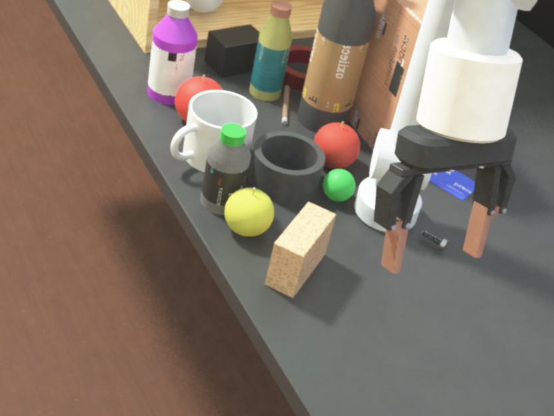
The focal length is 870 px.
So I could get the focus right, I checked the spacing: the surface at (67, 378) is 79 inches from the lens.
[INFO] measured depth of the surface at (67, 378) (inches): 79
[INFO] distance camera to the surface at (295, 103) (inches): 59
